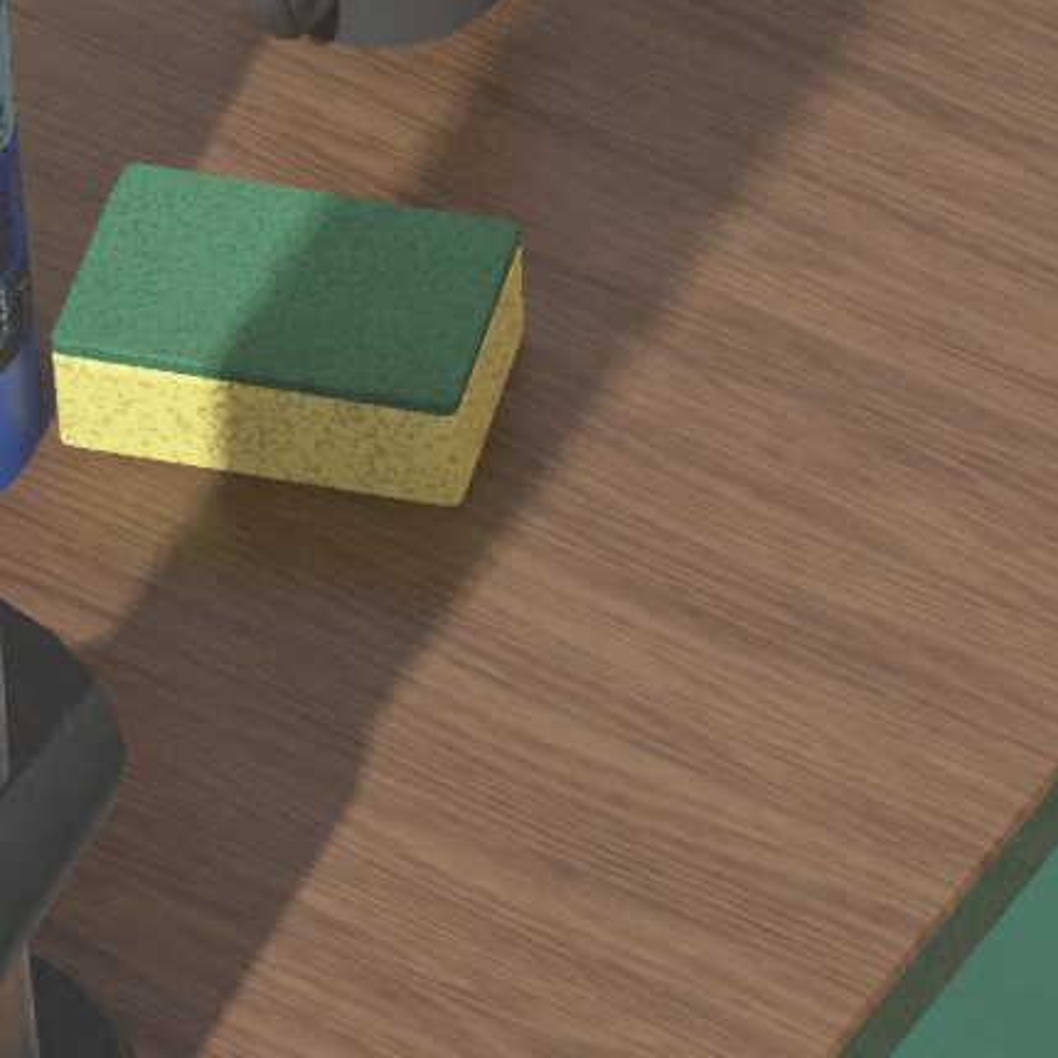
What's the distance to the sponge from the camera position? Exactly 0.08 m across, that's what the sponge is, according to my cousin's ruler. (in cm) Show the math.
Physical size ≈ 8.0 cm, as given
Endpoints: (264, 476), (310, 190)
Apparent size = √((310 − 264)² + (476 − 190)²) = 290 px
Focal length ≈ 7960 px
Distance from the camera = focal length × physical size ÷ apparent size = 7960 × 8.0 ÷ 290 = 219.6 cm
